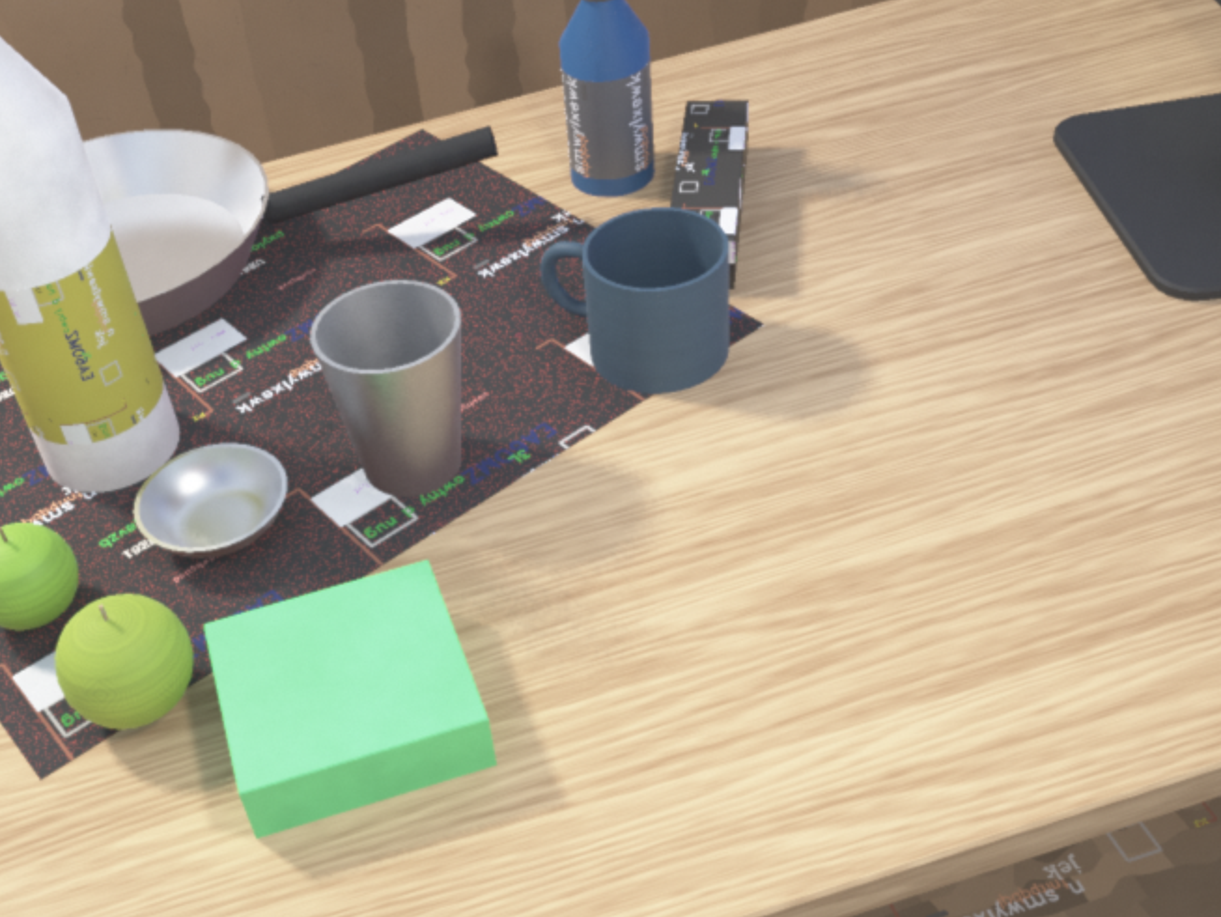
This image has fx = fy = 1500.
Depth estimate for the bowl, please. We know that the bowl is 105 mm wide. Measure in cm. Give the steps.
Actual span = 10.5 cm, as given
Edges: (144, 534), (281, 466)
Apparent span = √((281 − 144)² + (534 − 466)²) = 153 px
Distance from the camera = focal length × actual span / apparent span = 1500 × 10.5 / 153 = 102.9 cm
